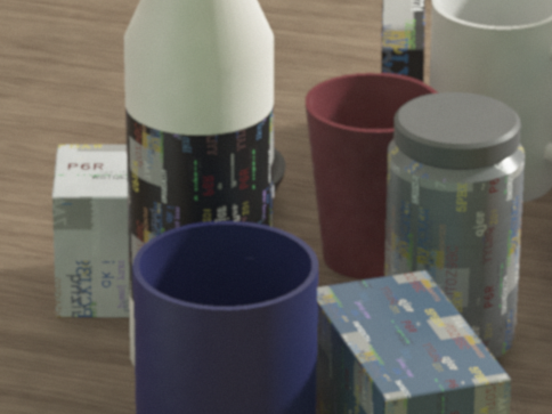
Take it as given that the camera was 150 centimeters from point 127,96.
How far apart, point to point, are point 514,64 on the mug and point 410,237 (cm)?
~20 centimeters
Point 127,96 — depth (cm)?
150 centimeters
